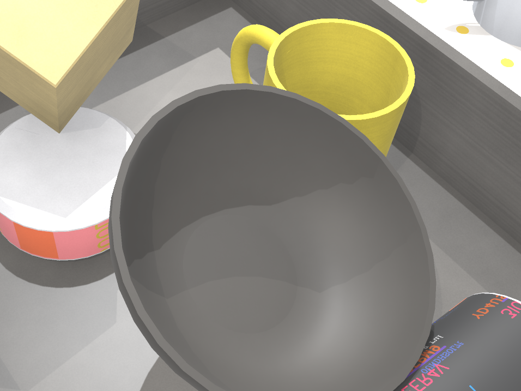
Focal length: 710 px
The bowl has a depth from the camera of 12.6 inches.
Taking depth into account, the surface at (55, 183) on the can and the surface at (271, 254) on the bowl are 4.6 inches apart.
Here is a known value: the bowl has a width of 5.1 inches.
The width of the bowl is 5.1 inches.
